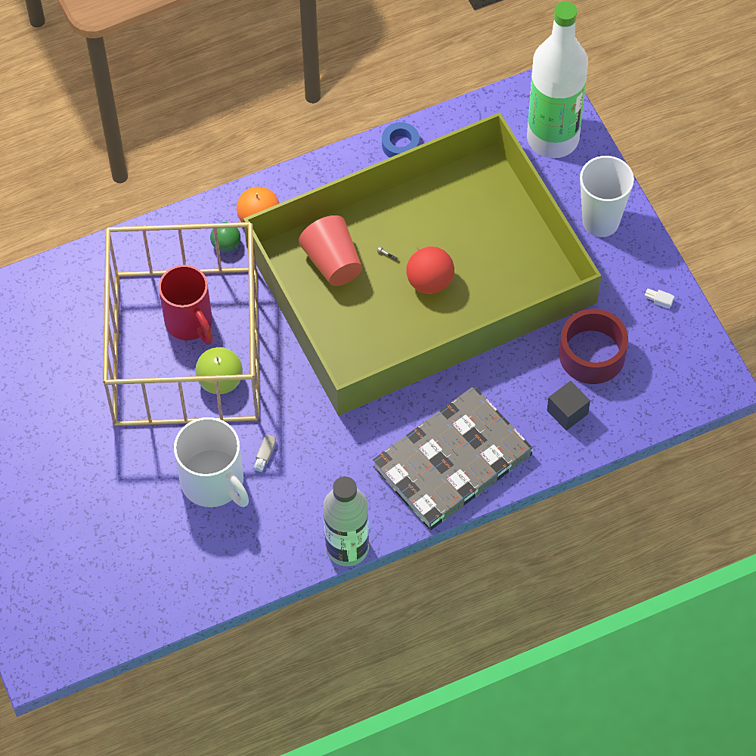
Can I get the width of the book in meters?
0.13
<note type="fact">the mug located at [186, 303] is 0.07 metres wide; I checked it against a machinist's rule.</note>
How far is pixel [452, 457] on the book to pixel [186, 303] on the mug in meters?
0.48
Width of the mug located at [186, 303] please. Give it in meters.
0.07
